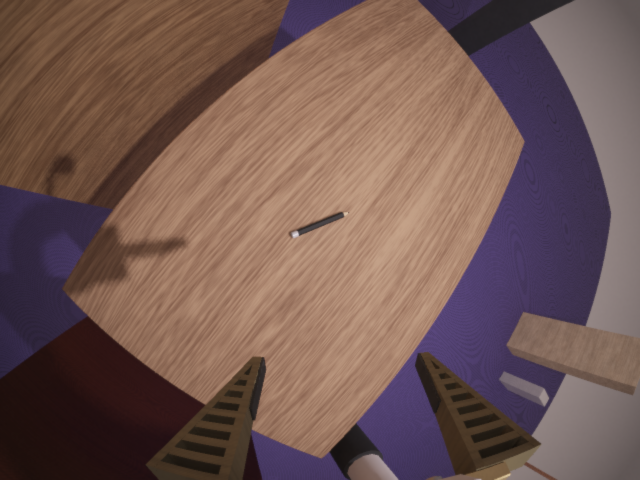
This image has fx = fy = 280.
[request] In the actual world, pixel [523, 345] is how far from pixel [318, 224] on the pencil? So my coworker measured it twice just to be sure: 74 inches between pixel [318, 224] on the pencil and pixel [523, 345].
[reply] 74 inches
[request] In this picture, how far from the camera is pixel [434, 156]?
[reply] about 15.2 inches
